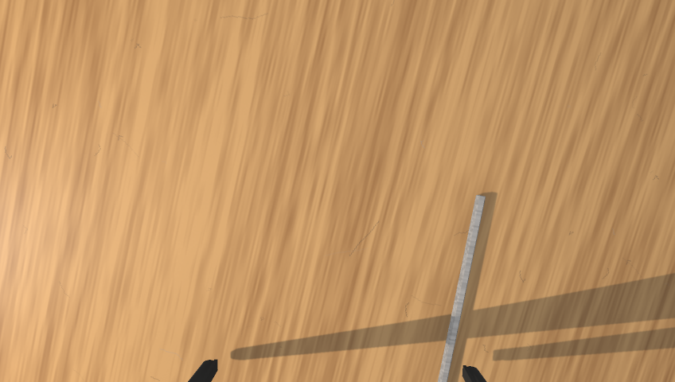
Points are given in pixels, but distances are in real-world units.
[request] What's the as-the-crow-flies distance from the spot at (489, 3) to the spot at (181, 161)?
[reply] 11.9cm.
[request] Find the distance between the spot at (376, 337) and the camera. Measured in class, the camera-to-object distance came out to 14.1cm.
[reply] 14.1cm.
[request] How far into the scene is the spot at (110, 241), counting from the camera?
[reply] 13.6cm.
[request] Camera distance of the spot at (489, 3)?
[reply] 13cm.
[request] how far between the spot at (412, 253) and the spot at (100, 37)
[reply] 13.1cm.
